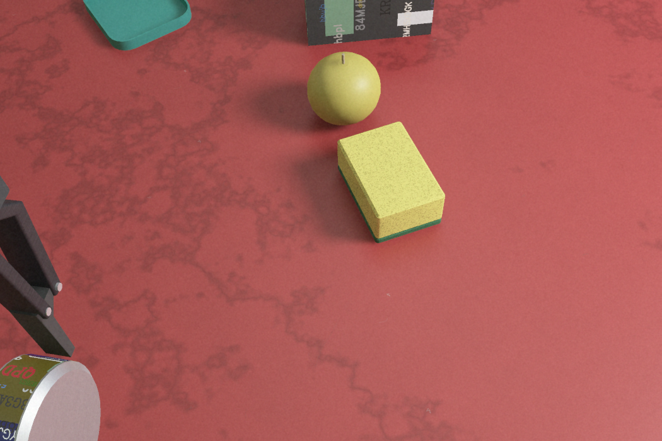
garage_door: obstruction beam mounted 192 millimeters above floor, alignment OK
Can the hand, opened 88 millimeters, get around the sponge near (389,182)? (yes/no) Yes.
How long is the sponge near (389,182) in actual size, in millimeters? 98 millimeters.
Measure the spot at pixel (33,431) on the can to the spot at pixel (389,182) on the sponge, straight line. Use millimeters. 360 millimeters.
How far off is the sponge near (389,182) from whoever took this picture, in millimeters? 620 millimeters.
